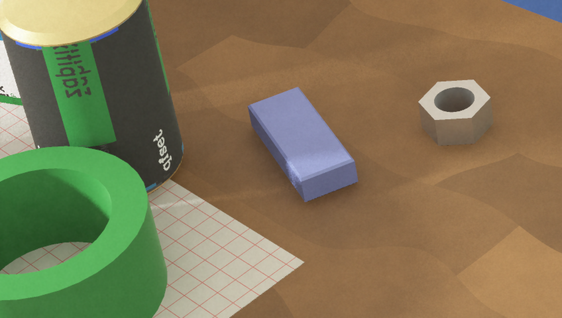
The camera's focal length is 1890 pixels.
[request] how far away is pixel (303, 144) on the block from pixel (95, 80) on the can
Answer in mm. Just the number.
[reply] 114
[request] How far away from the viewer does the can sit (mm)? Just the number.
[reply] 914
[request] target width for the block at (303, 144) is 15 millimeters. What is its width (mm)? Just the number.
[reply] 32
